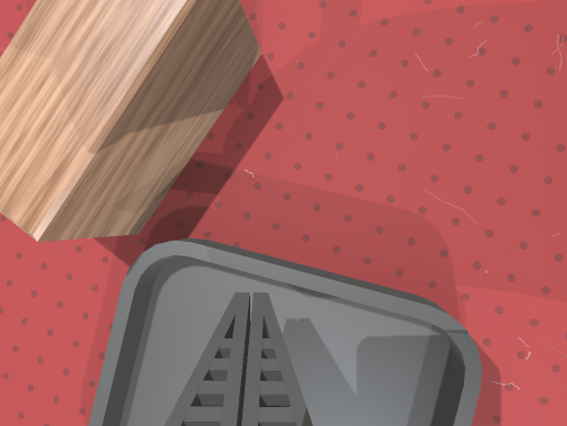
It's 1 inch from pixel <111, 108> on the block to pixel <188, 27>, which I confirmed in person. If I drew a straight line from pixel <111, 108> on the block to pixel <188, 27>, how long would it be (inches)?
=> 1 inch
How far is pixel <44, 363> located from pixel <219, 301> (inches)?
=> about 2.8 inches
